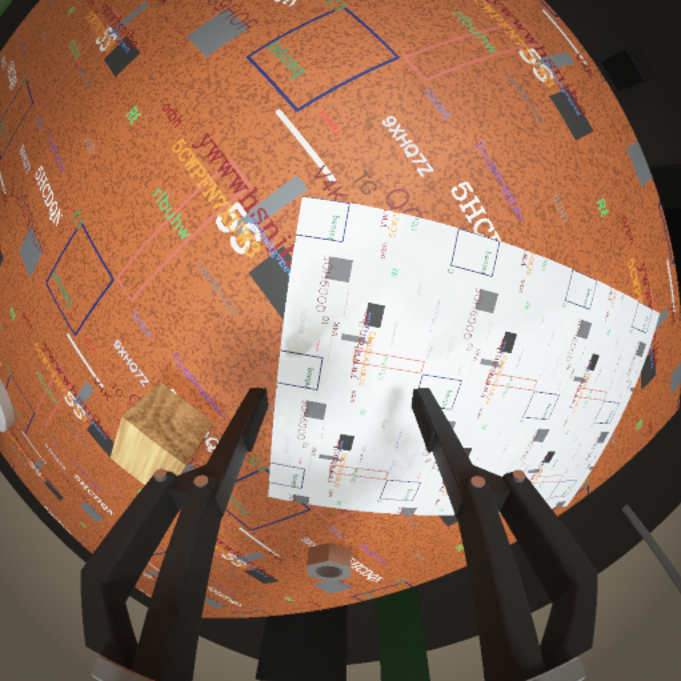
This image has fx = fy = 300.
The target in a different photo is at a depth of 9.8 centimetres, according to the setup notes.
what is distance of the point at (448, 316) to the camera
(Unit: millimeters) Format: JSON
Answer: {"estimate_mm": 162}
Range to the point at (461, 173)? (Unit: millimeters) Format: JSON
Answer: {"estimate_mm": 137}
